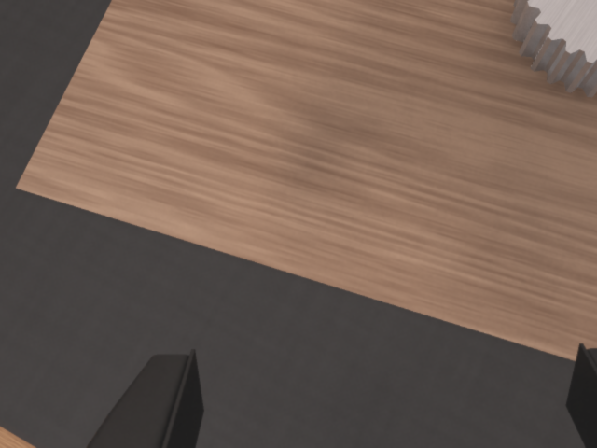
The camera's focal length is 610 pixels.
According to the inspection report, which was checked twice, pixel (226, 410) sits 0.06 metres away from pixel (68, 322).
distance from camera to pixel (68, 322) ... 0.21 metres
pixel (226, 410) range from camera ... 0.19 metres
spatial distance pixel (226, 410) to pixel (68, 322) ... 0.06 metres
